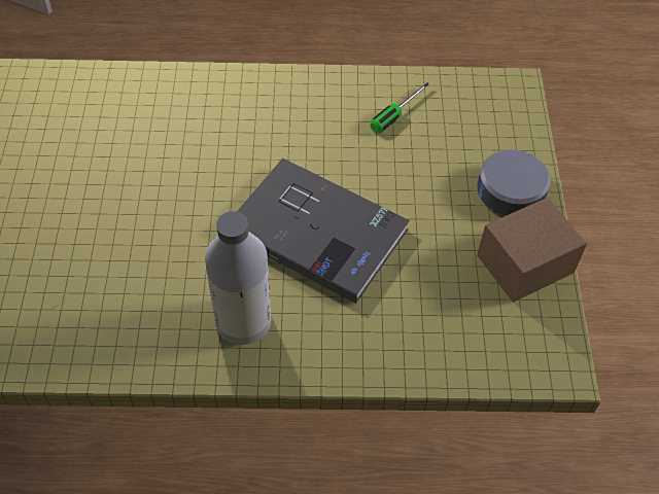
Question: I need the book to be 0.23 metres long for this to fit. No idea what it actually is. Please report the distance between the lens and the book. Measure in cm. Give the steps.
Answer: Actual size ≈ 18.2 cm
Edges: (253, 192), (384, 263)
Size in pixels = √((384 − 253)² + (263 − 192)²) = 149 px
Focal length ≈ 910 px
Depth = focal length × actual size ÷ size in pixels = 910 × 18.2 ÷ 149 = 111.2 cm
